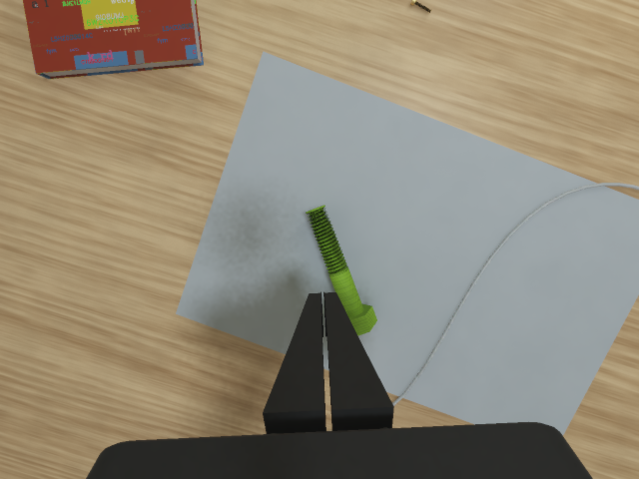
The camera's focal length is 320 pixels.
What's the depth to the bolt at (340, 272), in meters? 0.287 meters.
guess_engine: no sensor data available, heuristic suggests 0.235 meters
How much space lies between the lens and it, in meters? 0.287 meters.
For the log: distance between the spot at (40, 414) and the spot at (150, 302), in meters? 0.177 meters.
